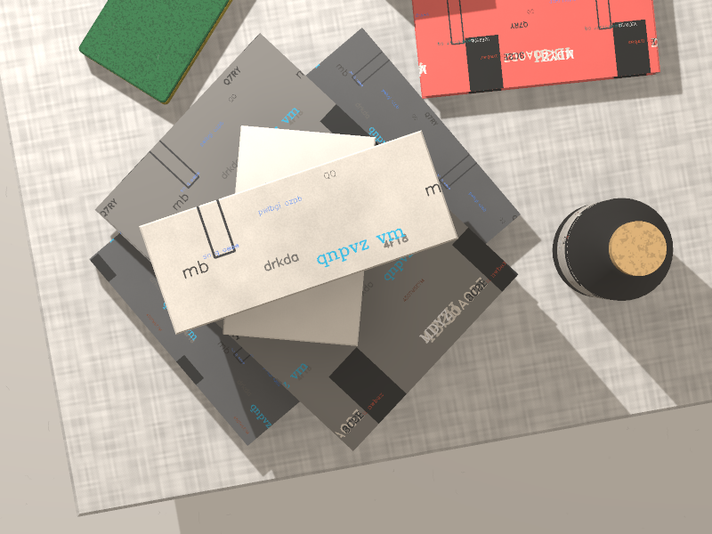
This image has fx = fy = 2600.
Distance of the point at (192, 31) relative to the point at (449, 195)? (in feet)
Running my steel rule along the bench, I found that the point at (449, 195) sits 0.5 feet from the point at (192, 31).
0.5 feet

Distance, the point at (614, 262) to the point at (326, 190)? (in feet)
0.5 feet

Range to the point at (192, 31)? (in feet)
4.3 feet

